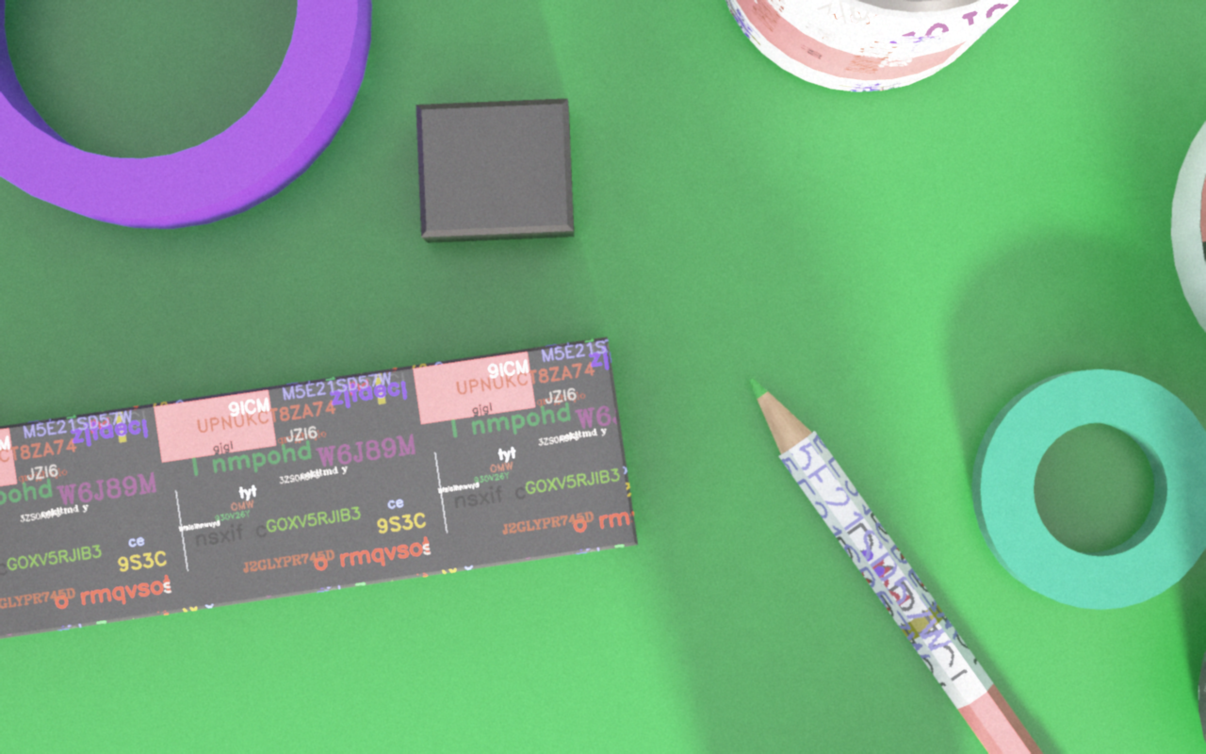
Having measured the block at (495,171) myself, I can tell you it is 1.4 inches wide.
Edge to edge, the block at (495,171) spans 1.4 inches.
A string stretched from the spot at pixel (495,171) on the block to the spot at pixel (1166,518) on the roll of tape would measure 7.1 inches.
